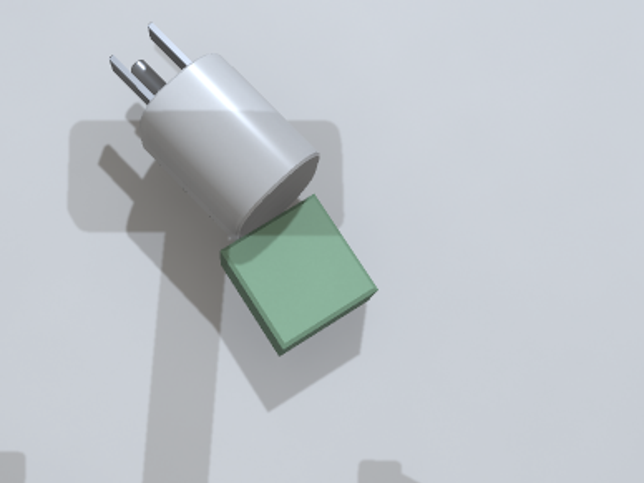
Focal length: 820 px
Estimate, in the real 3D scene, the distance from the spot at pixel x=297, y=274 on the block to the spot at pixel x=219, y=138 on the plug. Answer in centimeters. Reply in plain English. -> I'd say 3.7 centimeters.
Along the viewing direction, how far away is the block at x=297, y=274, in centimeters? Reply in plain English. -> Close to 19.6 centimeters.
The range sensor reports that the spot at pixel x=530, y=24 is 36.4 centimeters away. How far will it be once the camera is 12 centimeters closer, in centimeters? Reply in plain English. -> That would be 24.4 centimeters.
